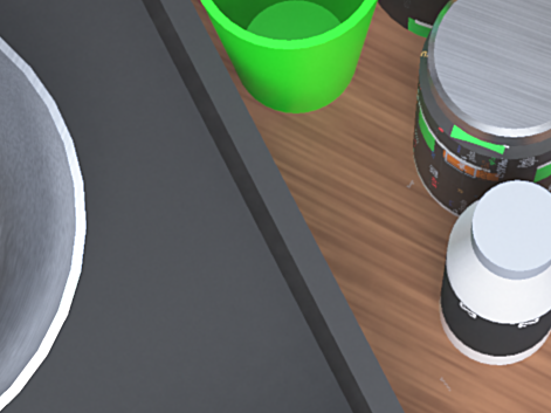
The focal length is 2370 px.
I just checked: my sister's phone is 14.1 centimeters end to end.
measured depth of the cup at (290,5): 90.5 centimeters
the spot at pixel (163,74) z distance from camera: 90.1 centimeters
